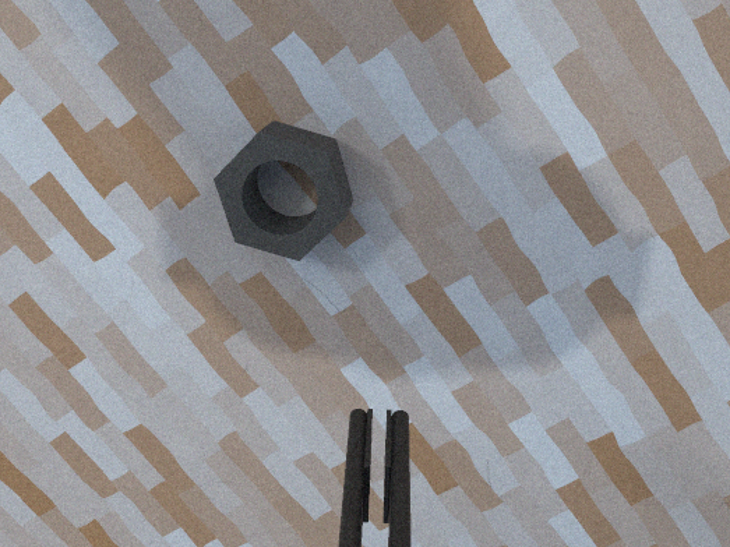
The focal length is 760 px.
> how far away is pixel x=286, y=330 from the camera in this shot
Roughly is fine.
9 inches.
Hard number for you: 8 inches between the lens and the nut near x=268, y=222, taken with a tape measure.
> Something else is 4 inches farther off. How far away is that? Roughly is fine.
12 inches.
